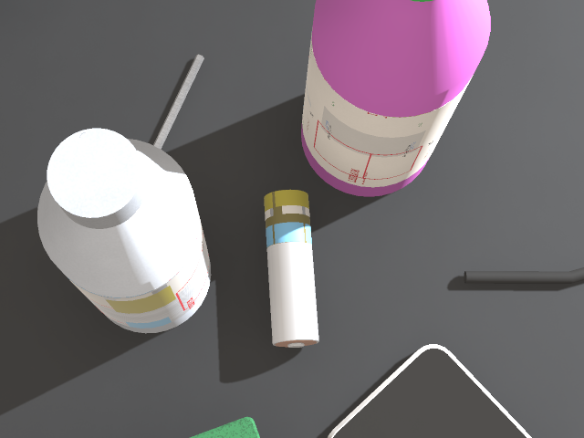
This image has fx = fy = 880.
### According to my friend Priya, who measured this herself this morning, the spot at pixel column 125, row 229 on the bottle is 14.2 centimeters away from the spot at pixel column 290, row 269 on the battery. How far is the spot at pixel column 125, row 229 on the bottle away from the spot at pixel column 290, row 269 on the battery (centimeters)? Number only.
14.2

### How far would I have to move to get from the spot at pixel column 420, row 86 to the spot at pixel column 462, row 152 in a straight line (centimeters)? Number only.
15.3

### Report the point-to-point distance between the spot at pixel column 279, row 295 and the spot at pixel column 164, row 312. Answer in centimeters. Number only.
6.5

